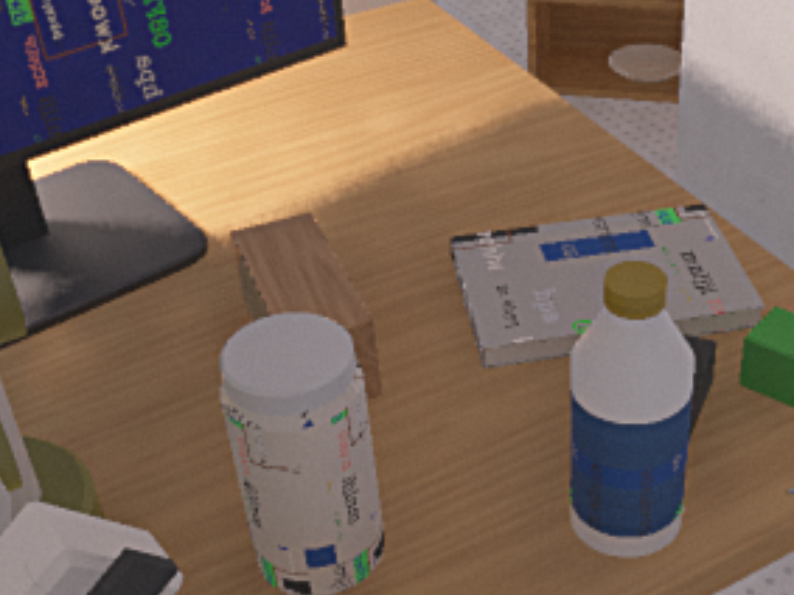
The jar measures 6.3 centimeters across.
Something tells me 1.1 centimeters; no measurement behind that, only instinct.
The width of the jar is 6.3 centimeters.
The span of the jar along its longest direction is 14.6 centimeters.
